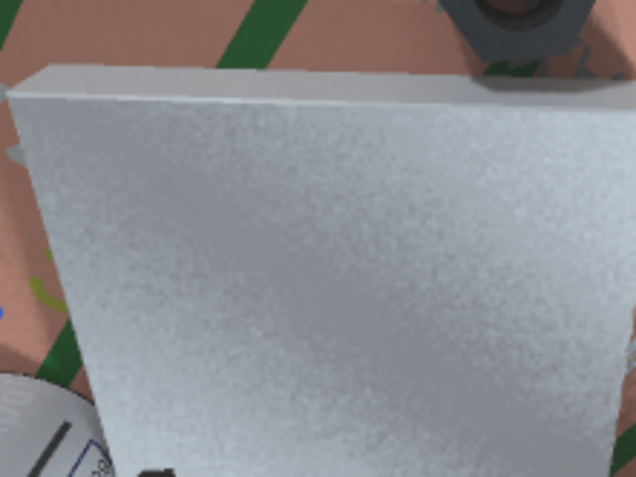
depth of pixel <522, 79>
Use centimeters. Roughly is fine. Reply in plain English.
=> Its depth is about 18 cm.
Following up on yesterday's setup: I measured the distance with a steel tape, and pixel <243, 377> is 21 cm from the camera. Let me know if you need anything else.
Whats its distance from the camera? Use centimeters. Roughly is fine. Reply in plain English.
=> The answer is 21 cm.
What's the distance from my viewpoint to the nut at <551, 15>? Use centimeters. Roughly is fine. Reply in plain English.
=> The camera is 16 cm from the nut at <551, 15>.
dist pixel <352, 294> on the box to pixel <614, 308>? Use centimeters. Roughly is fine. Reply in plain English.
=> Straight line: 6 cm.
